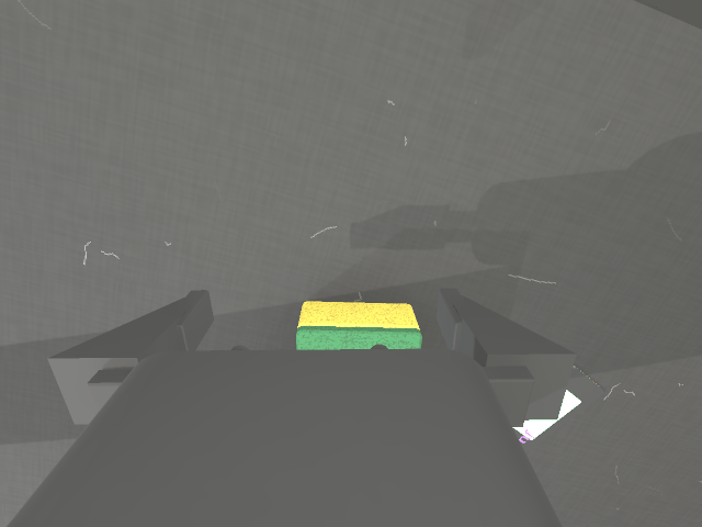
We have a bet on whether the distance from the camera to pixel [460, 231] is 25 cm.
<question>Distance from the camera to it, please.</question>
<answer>About 20 cm.</answer>
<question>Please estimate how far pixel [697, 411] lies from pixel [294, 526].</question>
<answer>About 33 cm.</answer>
